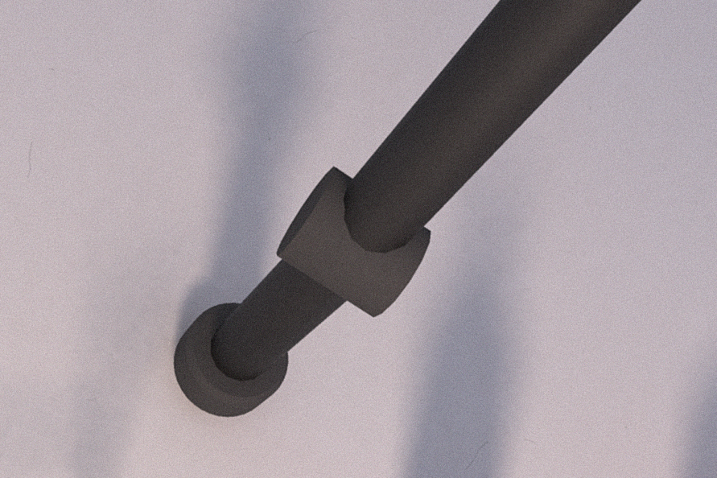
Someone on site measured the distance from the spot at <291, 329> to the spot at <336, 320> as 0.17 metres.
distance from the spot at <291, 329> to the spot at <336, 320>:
0.17 metres.
